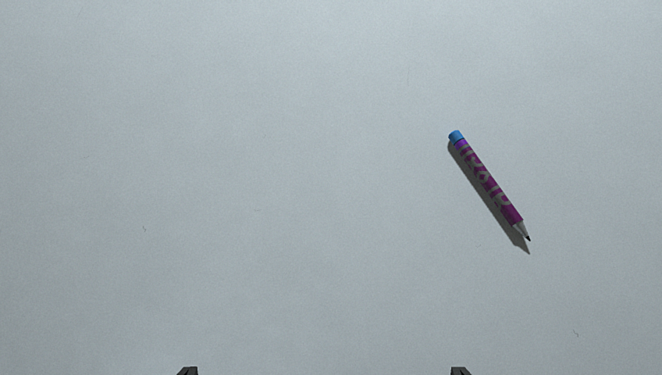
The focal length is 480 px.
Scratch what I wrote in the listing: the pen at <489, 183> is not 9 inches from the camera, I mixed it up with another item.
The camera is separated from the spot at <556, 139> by 14 inches.
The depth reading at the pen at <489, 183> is 13 inches.
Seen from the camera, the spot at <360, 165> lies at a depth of 14 inches.
